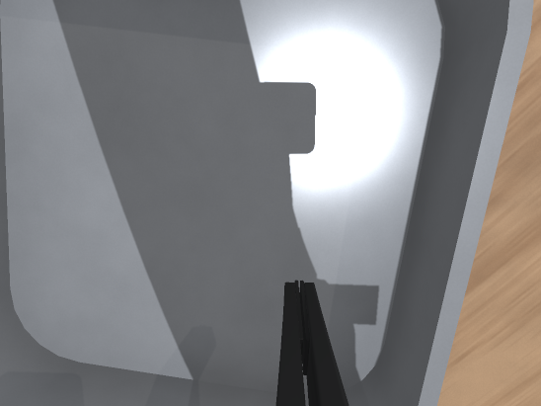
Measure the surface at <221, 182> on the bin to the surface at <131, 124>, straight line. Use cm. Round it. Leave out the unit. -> 6
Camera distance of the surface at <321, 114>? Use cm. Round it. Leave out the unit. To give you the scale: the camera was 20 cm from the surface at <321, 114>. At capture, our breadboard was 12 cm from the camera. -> 20
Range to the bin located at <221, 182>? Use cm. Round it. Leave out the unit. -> 21
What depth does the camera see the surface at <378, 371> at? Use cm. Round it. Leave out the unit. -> 22
